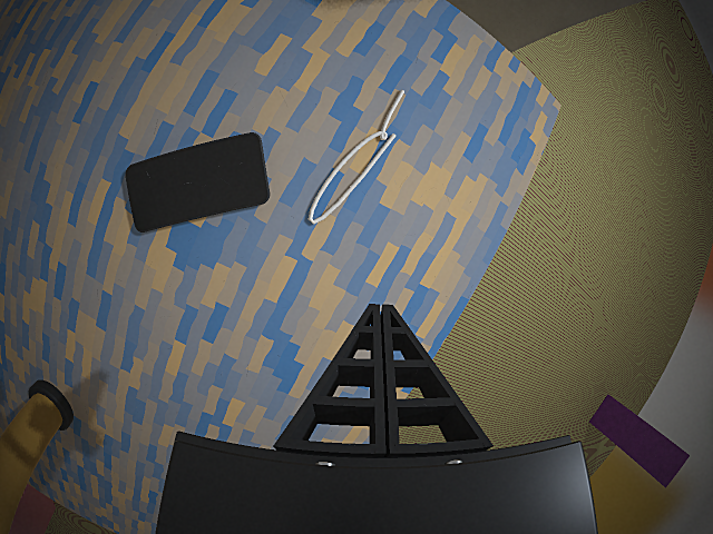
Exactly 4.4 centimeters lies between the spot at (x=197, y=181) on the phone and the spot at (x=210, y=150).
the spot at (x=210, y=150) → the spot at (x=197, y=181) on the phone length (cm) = 4.4
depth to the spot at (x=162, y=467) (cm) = 46.9
